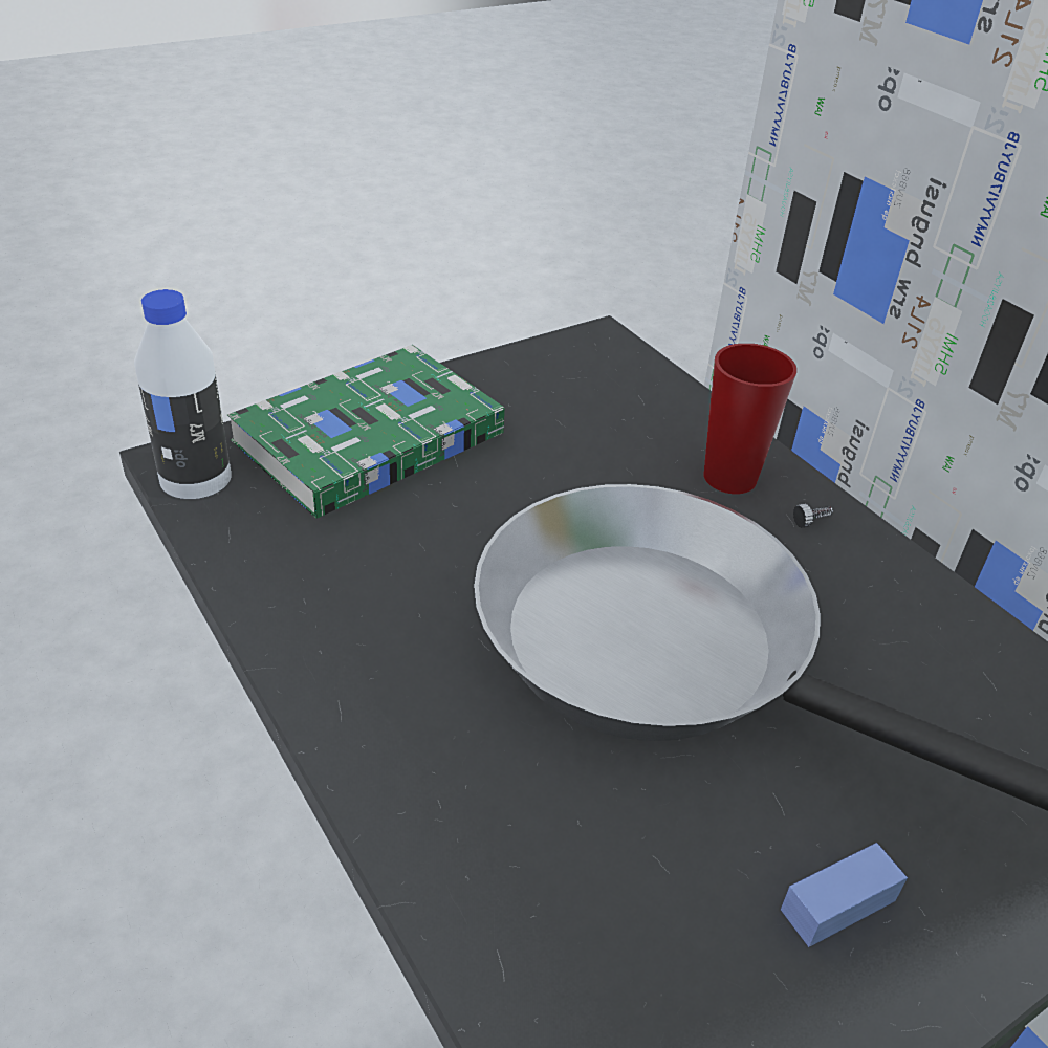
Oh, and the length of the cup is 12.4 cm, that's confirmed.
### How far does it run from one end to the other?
The true length of the cup, not its pixel size, is 12.4 cm.

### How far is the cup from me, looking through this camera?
Relative to the camera, the cup sits at a depth of 83.4 cm.

